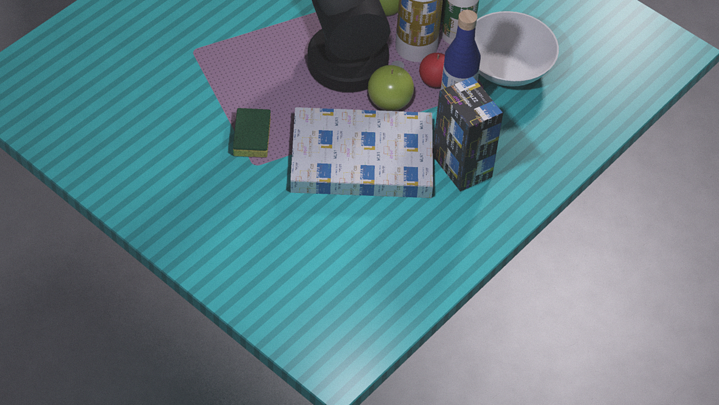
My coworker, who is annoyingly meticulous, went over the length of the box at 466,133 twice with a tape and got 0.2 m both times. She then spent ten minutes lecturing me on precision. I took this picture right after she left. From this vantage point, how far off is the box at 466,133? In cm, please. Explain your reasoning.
True size = 20.0 cm (your figure)
Opposite edges: (460, 190), (474, 78)
Size in pixels = sqrt((474 - 460)**2 + (190 - 78)**2) = 113 px
Focal length ~ 1500 px
Distance from the camera = focal length * true size / size in pixels = 1500 * 20.0 / 113 = 265.5 cm
